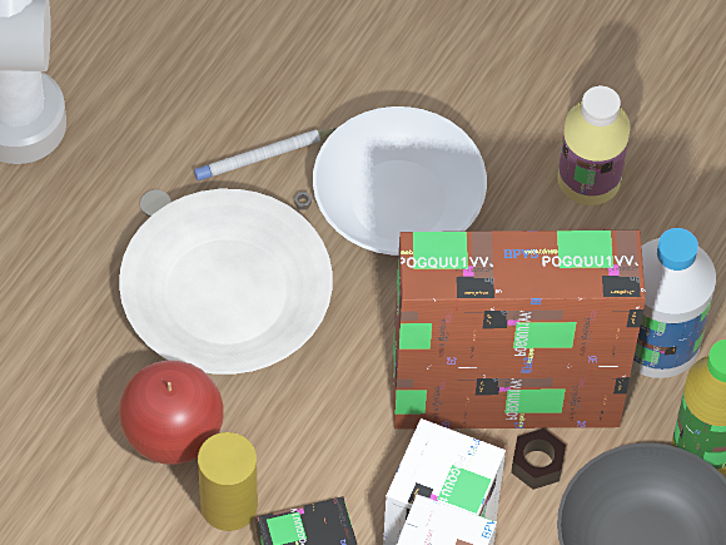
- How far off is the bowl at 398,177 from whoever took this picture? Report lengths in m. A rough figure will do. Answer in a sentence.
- It's 2.5 meters away.
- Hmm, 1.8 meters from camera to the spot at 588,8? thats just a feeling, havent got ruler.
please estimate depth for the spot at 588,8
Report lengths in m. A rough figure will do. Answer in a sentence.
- The camera is 2.6 meters from the spot at 588,8.
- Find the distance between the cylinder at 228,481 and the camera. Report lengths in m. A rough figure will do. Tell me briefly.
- Somewhere near 2.3 meters.
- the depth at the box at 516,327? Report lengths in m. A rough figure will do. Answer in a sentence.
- It's 2.3 meters away.
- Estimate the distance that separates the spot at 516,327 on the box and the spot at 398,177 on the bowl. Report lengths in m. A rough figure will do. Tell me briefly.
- 0.3 meters
